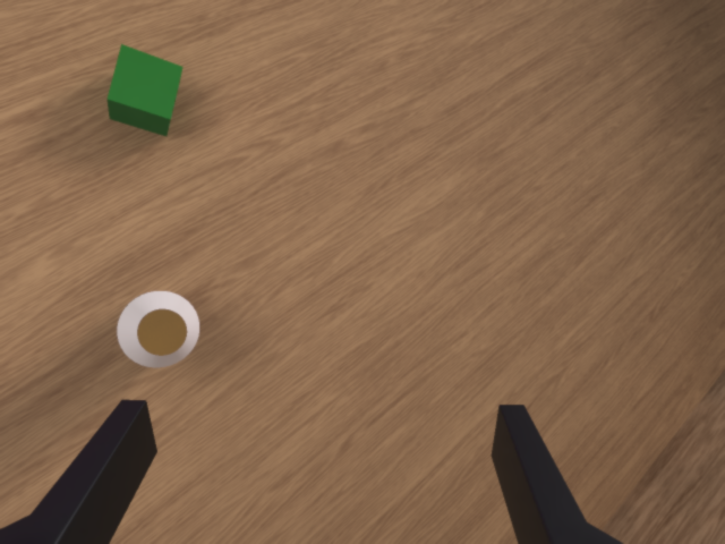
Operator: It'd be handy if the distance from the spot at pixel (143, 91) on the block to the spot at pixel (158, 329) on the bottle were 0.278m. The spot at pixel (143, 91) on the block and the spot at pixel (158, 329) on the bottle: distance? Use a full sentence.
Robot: Measured point to point, the spot at pixel (143, 91) on the block and the spot at pixel (158, 329) on the bottle are 0.204m apart.
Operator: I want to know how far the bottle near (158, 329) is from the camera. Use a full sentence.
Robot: The bottle near (158, 329) has a depth from the camera of 0.316m.
